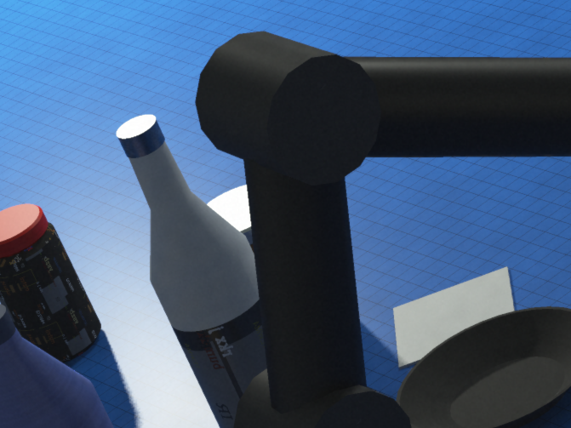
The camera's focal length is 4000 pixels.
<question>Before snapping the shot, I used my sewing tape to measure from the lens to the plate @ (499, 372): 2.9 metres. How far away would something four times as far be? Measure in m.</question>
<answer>Going by the figure you gave, it's 11.6 metres.</answer>
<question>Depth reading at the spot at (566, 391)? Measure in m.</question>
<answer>That's 2.82 metres.</answer>
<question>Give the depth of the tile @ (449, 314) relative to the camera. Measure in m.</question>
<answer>The depth is 3.01 metres.</answer>
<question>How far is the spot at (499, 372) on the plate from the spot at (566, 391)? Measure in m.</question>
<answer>It comes to 0.09 metres.</answer>
